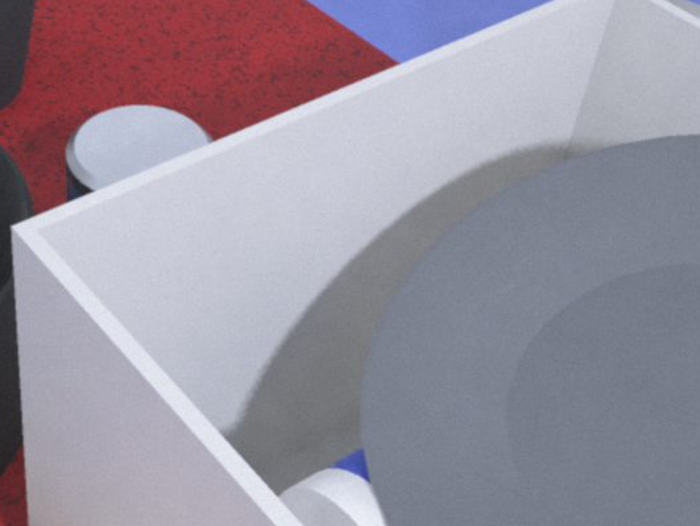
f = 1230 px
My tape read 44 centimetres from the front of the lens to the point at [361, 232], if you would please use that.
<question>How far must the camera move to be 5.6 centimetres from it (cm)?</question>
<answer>38.4 centimetres</answer>
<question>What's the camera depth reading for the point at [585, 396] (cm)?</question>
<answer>36.7 centimetres</answer>
